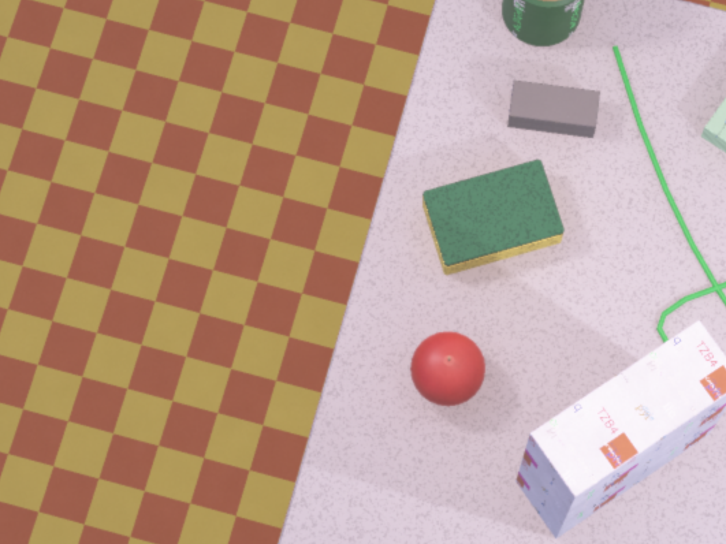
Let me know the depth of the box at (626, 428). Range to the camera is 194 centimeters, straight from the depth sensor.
194 centimeters from the camera.
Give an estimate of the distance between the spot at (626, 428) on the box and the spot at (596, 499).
Straight line: 14 centimeters.
